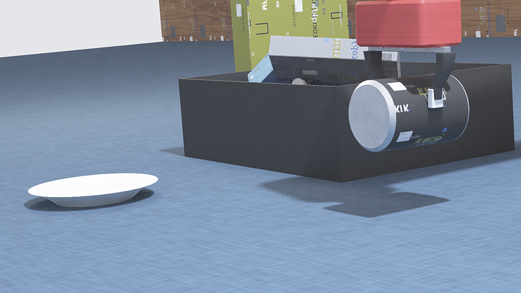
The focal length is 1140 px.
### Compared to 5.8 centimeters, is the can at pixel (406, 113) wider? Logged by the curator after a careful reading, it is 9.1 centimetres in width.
Yes

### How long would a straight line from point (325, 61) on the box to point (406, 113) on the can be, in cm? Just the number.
56

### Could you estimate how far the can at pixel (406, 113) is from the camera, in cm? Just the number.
144.7

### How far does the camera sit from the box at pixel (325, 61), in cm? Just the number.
199.2

